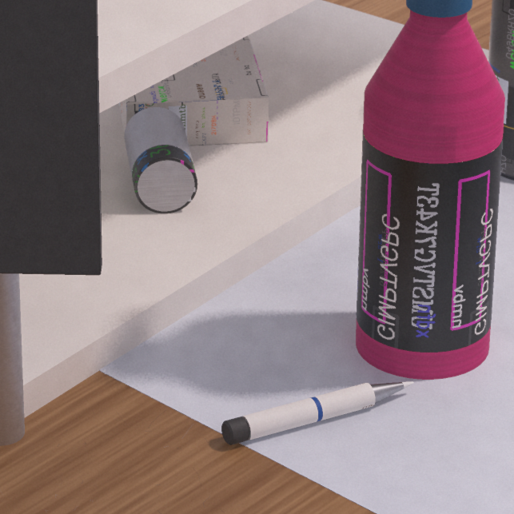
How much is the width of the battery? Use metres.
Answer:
0.032
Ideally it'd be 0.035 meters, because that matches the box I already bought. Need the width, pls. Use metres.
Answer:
0.032
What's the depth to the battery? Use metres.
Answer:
1.302
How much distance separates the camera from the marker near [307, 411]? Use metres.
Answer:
1.162
